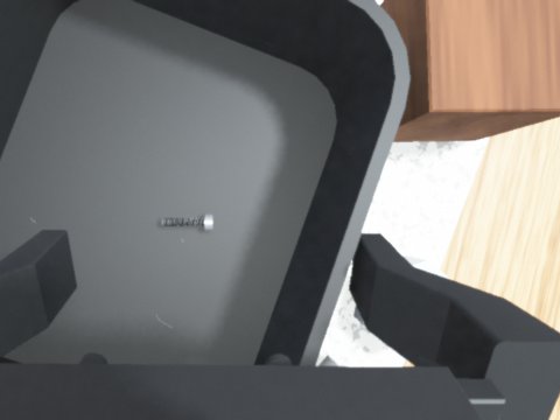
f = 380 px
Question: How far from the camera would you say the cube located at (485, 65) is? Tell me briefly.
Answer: The depth at the cube located at (485, 65) is 5.4 inches.

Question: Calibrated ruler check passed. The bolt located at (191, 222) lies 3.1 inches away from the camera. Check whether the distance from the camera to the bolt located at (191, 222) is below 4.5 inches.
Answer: yes

